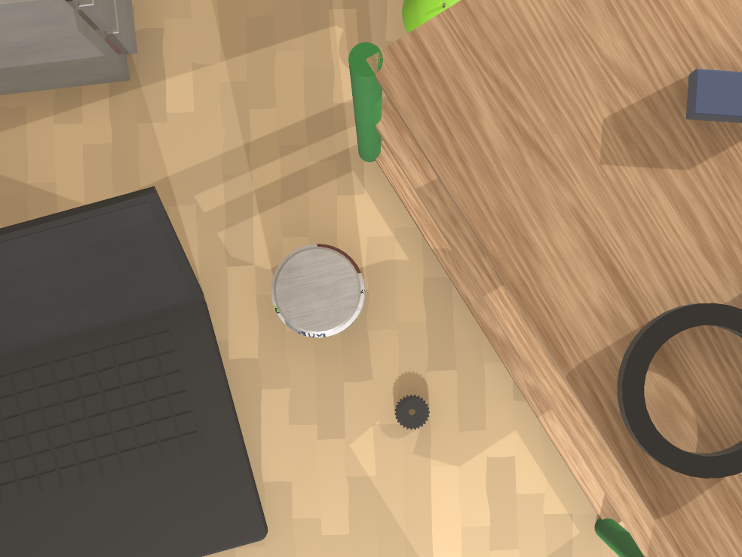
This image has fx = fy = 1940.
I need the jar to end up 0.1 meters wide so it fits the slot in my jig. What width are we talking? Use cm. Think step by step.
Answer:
Distance from the camera ≈ 164.2 cm
Opposite edges: (274, 305), (361, 276)
Size in pixels = √((361 − 274)² + (305 − 276)²) = 92 px
True size = distance from the camera × size in pixels / focal length = 164.2 × 92 / 1940 = 7.8 cm
